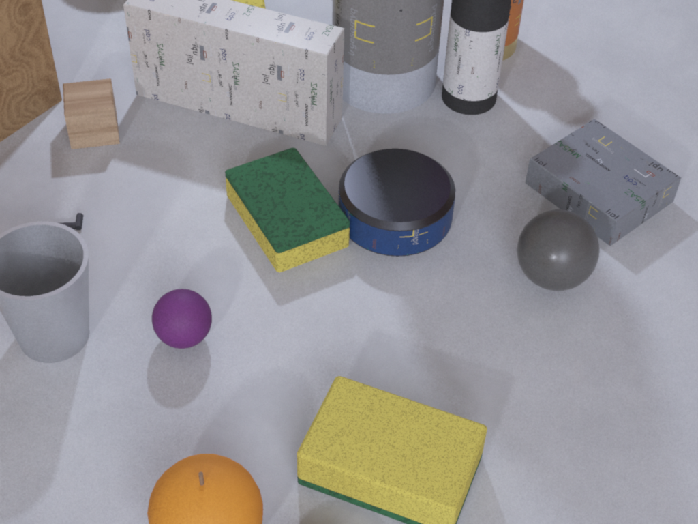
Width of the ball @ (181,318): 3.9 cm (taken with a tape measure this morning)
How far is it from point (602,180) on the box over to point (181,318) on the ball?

33.5 cm

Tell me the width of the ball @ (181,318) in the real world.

3.9 cm

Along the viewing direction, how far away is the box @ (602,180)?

87 cm

